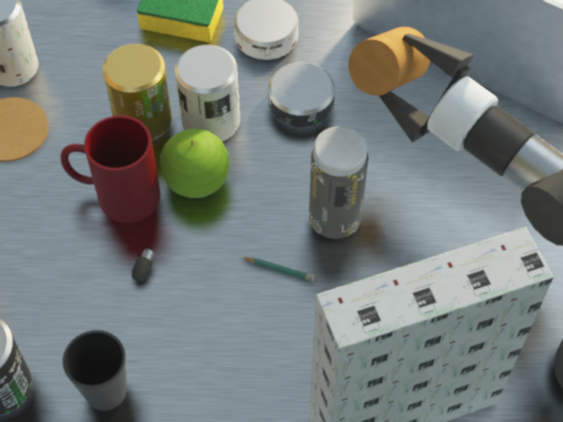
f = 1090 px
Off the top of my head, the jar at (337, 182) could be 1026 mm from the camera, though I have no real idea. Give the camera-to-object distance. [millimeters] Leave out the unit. 1185
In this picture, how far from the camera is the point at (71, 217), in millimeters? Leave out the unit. 1312
